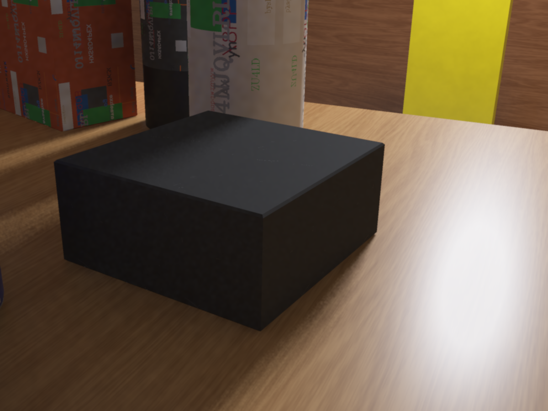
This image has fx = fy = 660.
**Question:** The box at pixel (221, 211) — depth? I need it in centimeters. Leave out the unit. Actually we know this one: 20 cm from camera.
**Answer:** 20

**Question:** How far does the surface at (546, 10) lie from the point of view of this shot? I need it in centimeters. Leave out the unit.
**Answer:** 257.5

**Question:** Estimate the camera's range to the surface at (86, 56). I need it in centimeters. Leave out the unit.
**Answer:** 40.7

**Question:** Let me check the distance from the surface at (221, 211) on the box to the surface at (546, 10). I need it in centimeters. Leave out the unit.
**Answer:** 271.7

